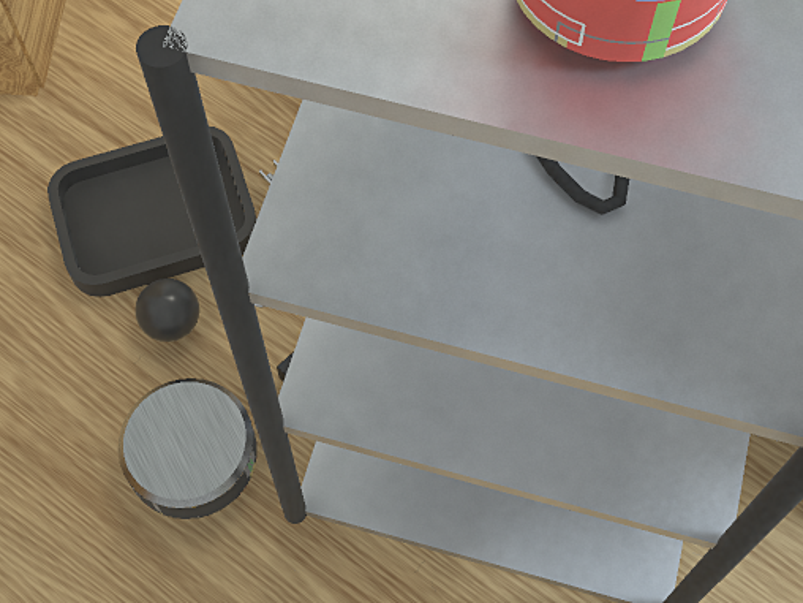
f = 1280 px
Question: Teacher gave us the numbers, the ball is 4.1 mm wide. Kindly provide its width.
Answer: That 4.1 mm doesn't fit this picture. I'd estimate 4.1 cm.

